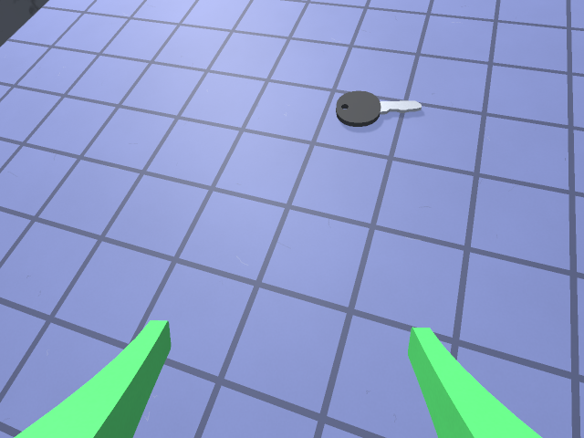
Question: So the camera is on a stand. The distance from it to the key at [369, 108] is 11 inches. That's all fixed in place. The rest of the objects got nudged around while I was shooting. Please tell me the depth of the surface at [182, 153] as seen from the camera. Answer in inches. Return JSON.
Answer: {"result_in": 11}

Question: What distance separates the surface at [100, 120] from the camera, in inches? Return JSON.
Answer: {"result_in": 12}

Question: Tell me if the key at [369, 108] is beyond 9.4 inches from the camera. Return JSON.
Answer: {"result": true}

